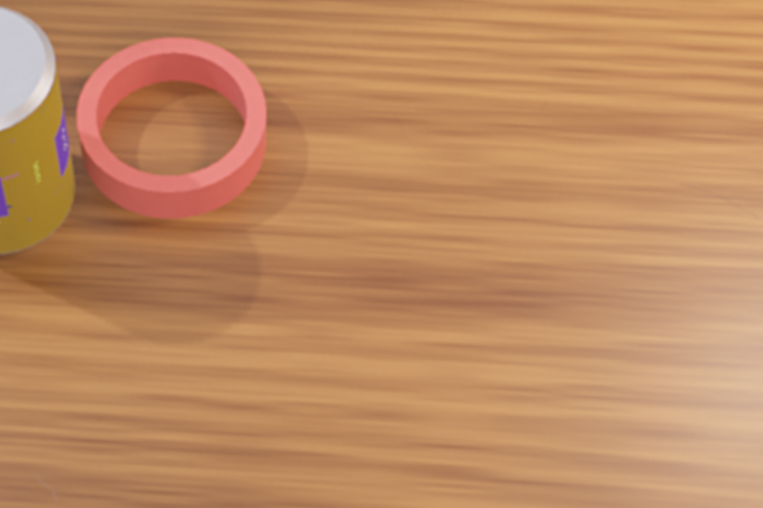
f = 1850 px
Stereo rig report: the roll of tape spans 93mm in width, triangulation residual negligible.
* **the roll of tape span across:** 93mm.
